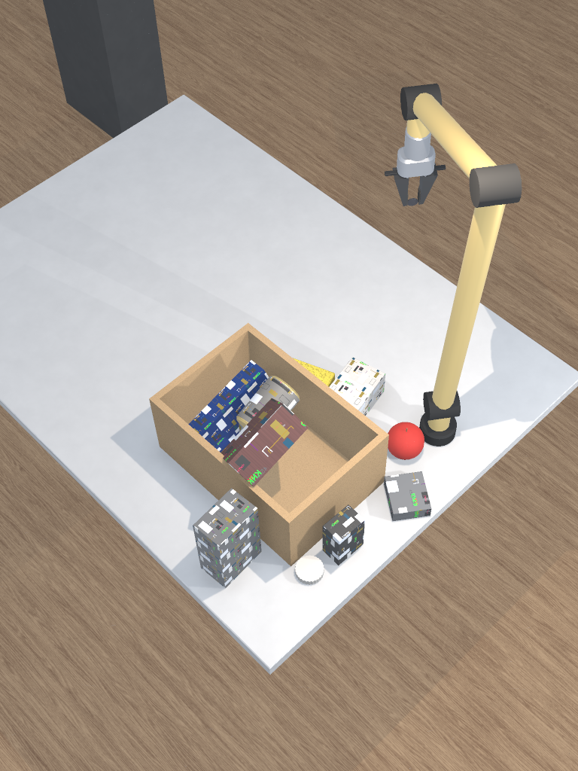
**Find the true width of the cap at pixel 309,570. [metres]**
0.05

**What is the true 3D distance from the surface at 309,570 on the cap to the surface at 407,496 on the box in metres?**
0.24

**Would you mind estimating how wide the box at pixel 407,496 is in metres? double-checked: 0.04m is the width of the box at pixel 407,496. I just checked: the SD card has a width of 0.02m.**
0.04

